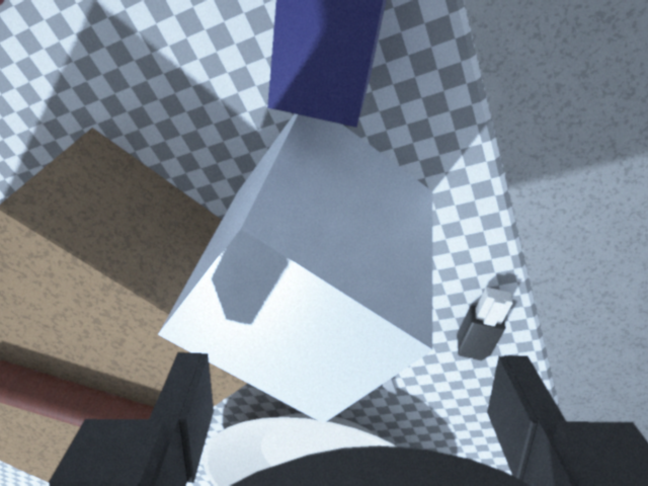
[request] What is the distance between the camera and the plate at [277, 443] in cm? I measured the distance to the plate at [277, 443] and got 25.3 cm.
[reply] 25.3 cm
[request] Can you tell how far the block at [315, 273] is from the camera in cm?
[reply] 9.7 cm
